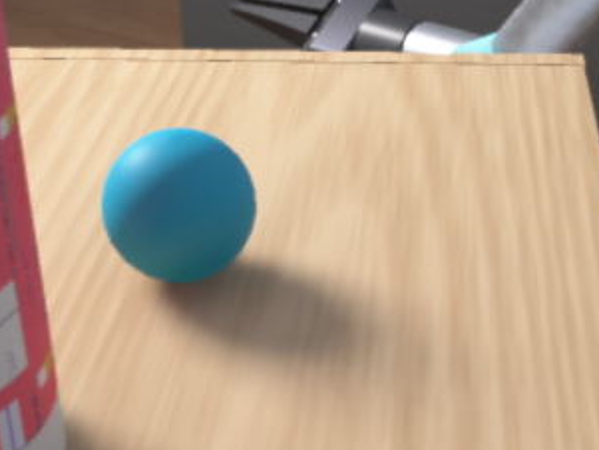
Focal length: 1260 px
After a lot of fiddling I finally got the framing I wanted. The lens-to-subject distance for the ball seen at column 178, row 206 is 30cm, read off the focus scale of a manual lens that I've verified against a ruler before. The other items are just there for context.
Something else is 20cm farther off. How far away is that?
50cm.
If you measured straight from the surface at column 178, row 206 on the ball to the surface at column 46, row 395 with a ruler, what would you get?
6.5cm.
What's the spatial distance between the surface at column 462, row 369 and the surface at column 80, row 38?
294.5cm.
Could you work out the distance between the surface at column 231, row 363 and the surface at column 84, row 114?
15.4cm.
